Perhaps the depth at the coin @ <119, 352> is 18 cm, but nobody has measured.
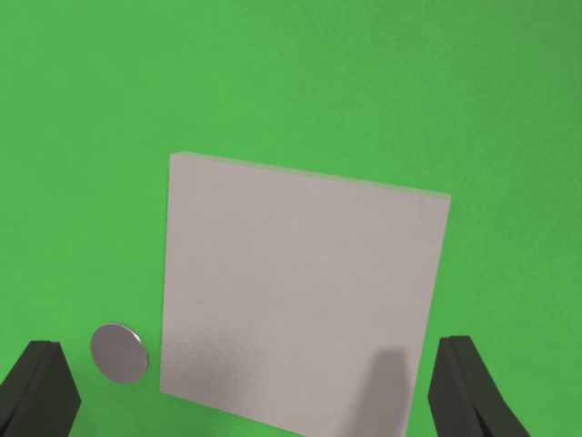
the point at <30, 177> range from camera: 20 cm
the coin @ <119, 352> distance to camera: 20 cm
